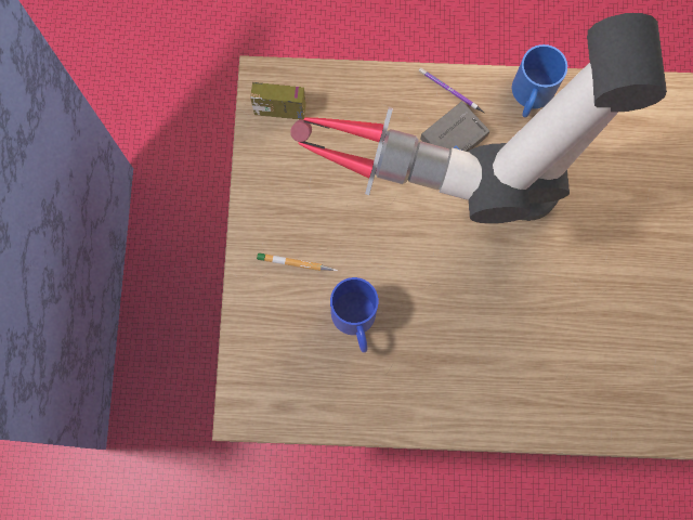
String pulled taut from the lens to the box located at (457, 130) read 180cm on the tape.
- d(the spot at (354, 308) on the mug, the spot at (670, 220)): 65cm
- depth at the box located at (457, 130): 180cm
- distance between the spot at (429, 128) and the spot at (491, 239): 25cm
